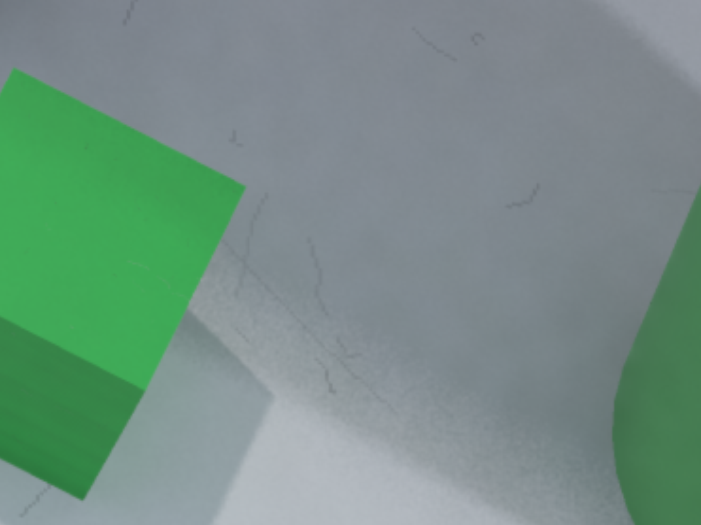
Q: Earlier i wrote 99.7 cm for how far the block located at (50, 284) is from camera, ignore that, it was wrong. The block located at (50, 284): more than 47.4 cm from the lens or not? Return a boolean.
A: True
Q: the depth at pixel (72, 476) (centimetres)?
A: The camera is 74.1 cm from pixel (72, 476).
